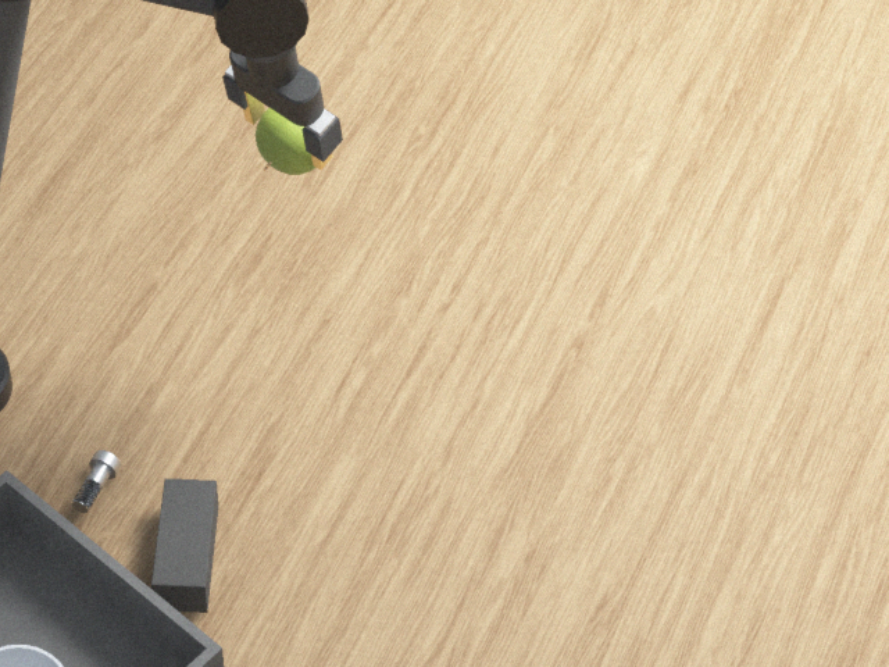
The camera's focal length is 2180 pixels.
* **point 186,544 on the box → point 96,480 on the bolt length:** 0.14 metres.
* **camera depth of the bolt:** 2.21 metres.
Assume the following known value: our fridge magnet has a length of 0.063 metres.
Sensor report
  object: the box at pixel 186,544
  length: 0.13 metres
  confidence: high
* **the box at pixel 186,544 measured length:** 0.13 metres.
